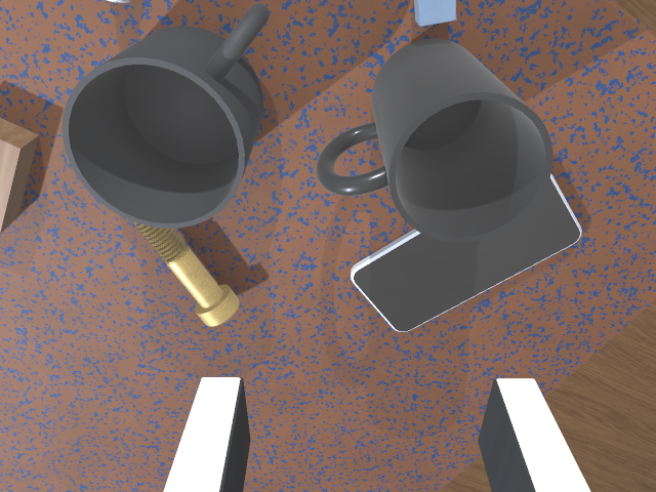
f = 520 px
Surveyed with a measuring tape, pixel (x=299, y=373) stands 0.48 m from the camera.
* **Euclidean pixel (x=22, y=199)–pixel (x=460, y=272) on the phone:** 0.337 m
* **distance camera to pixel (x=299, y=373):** 0.48 m
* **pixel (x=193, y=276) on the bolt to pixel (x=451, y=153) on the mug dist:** 0.208 m
